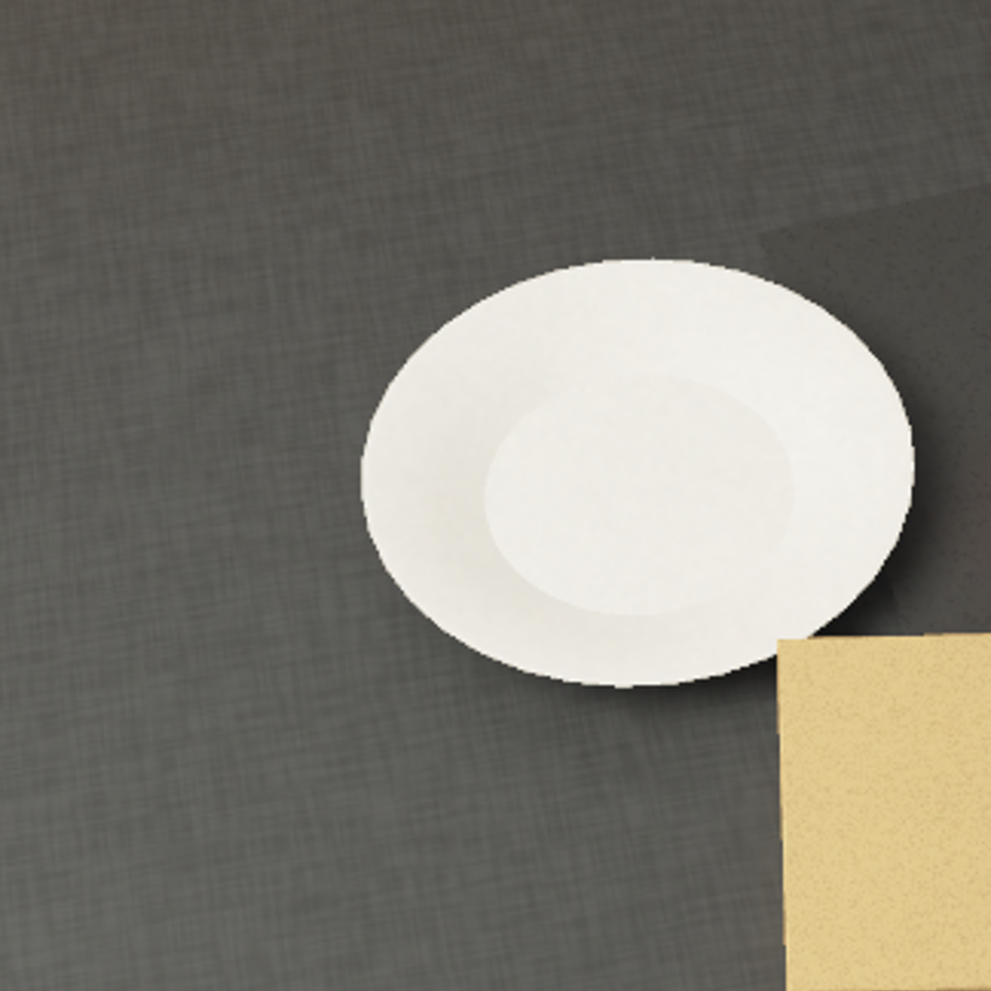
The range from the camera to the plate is 117.7cm.
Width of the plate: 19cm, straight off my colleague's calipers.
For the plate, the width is 19cm.
